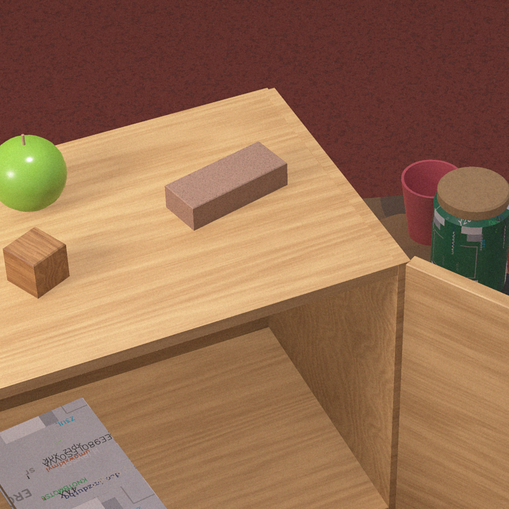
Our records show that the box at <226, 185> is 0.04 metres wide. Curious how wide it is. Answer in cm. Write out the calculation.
Actual size = 4.0 cm, as given
There's nothing to calculate: the width is 4.0 cm.
